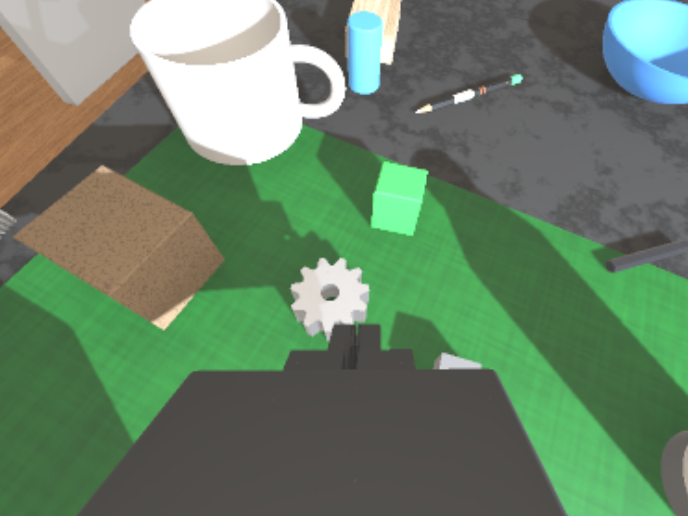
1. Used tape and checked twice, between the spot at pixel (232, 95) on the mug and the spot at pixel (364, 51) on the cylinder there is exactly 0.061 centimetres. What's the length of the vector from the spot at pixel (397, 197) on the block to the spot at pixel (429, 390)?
13.9 centimetres
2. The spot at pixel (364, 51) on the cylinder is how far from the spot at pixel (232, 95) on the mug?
About 11.6 centimetres, going by the photo. Is 0.061 centimetres a typo?
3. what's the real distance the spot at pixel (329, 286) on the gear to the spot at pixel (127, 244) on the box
10 centimetres
